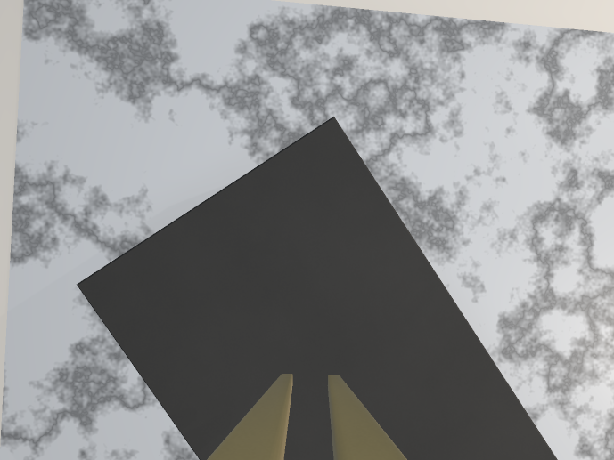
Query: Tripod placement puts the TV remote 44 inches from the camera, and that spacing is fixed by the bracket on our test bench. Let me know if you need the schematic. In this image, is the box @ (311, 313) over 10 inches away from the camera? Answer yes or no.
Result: No
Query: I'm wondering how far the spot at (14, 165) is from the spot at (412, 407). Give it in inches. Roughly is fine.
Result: Approx. 11 inches
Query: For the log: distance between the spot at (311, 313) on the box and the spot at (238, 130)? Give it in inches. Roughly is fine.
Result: Approx. 5 inches
